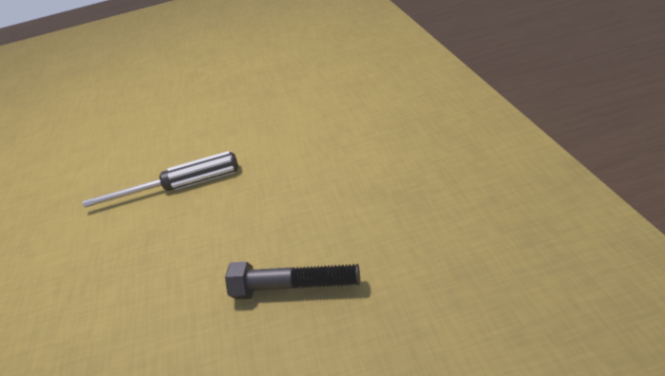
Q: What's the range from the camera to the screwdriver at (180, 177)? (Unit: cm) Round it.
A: 50 cm.
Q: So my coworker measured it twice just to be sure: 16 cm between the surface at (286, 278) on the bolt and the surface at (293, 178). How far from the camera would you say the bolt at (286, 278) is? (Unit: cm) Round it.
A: 40 cm.
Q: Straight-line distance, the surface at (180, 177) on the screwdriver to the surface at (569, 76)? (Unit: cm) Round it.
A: 215 cm.
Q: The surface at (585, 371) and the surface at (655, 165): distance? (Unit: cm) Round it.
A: 170 cm.
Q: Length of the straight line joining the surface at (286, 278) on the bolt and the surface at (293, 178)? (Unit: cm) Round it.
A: 16 cm.
